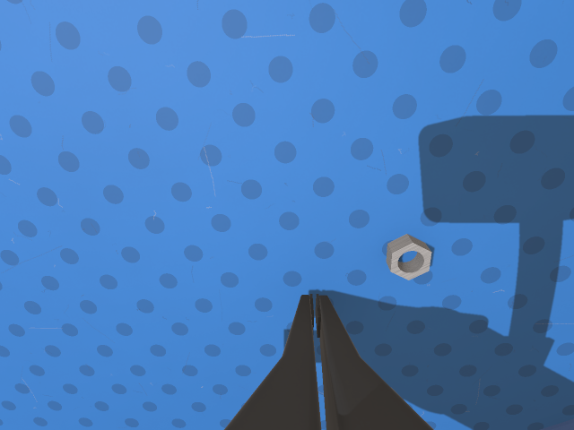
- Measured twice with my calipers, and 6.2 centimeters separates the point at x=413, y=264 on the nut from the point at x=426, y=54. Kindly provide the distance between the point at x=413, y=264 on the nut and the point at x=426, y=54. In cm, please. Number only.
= 6.2
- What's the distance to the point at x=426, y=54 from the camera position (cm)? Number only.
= 8.2
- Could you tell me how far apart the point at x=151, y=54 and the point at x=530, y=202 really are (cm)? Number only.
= 11.7
